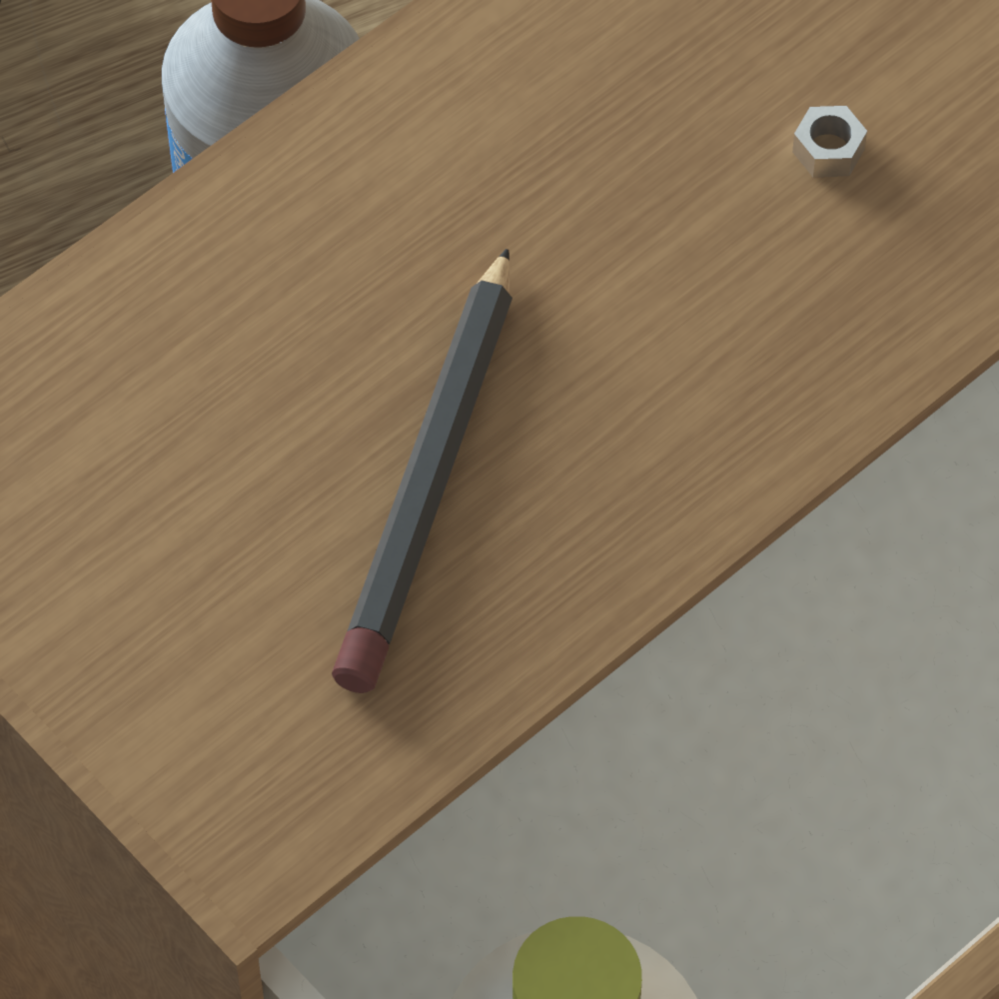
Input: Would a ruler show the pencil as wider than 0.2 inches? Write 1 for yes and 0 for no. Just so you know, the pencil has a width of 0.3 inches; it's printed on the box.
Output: 1.
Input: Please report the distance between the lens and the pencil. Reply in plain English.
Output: The distance from the camera to the pencil is 28.5 inches.
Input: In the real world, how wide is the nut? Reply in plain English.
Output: Edge to edge, the nut spans 0.5 inches.
